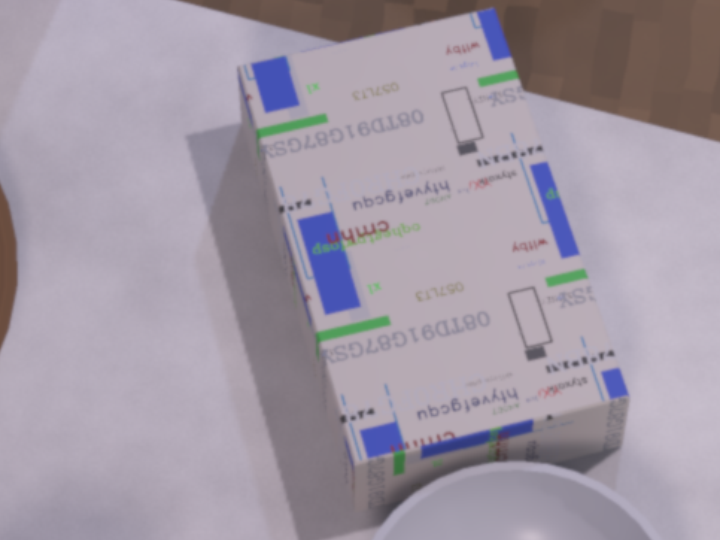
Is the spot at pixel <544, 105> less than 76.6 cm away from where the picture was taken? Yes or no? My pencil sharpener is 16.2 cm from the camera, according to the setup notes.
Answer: No
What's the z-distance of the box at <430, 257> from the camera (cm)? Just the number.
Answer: 98.7
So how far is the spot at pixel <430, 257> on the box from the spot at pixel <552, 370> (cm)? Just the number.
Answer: 5.8
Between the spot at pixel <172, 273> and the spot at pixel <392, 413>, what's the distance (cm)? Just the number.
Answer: 11.2
